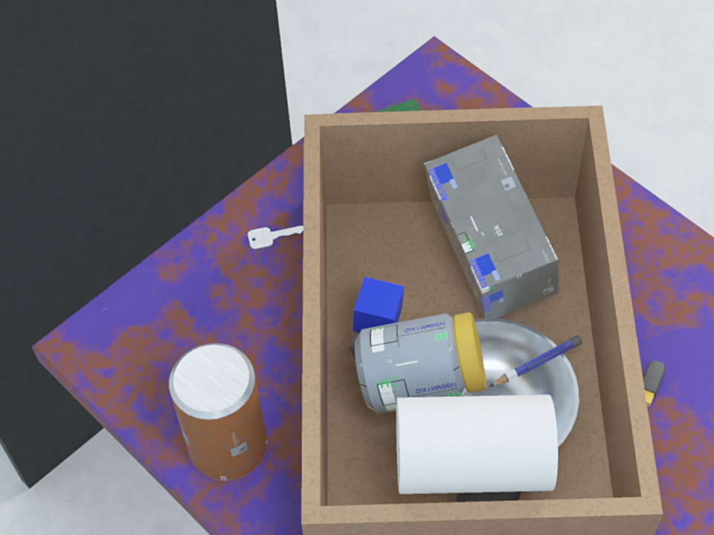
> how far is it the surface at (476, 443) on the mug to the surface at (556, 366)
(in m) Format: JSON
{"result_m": 0.21}
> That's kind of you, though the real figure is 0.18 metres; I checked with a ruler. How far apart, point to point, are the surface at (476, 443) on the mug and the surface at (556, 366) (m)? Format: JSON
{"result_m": 0.18}
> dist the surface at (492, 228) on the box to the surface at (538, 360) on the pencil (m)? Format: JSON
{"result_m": 0.101}
